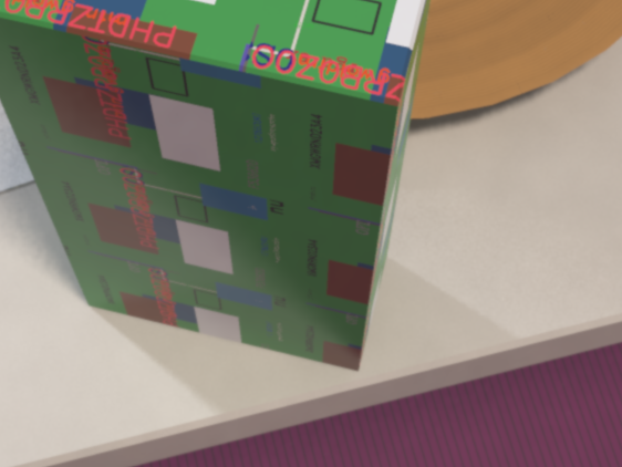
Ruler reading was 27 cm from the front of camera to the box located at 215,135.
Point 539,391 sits 124.2 cm from the camera.
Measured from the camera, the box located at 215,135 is 27 cm away.
